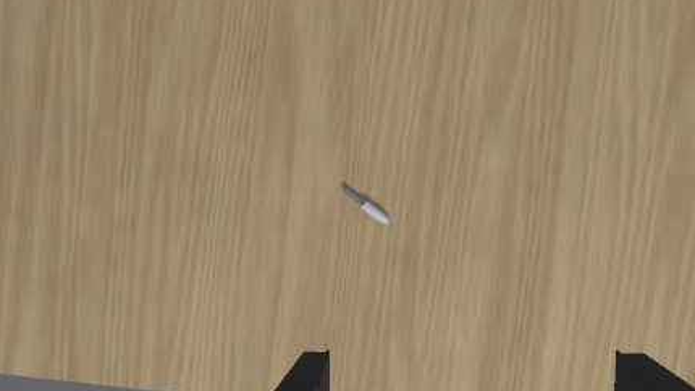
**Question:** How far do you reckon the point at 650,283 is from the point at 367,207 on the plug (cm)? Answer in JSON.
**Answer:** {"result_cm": 21.5}

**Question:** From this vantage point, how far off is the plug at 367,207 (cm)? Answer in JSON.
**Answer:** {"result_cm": 38.5}

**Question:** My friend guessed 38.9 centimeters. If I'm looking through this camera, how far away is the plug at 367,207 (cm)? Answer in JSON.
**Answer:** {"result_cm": 38.5}

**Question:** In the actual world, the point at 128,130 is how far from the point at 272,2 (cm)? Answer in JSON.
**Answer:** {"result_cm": 13.8}

